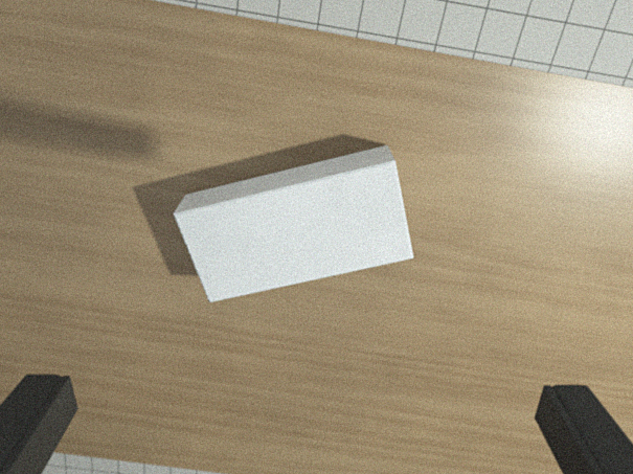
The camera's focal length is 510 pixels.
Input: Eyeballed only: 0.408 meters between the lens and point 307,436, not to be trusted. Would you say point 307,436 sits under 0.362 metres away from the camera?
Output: Yes
